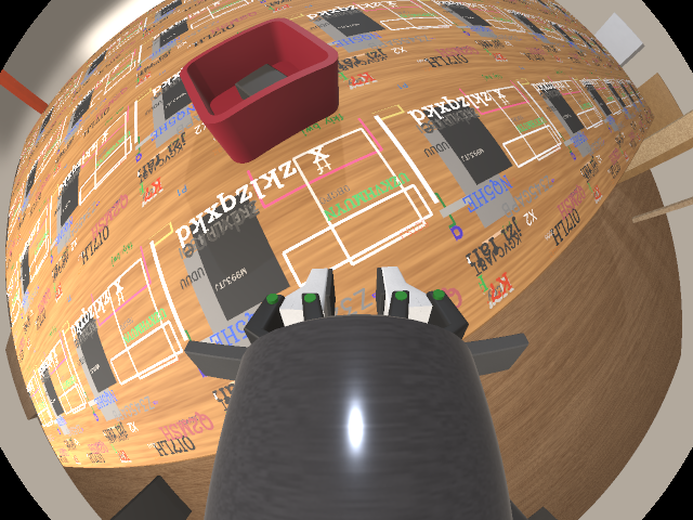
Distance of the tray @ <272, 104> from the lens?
11.7 cm.

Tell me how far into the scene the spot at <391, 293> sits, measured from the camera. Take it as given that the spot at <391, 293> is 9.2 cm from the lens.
9.2 cm.

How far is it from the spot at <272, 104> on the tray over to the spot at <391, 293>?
11.7 cm.

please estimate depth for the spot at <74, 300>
13.1 cm.

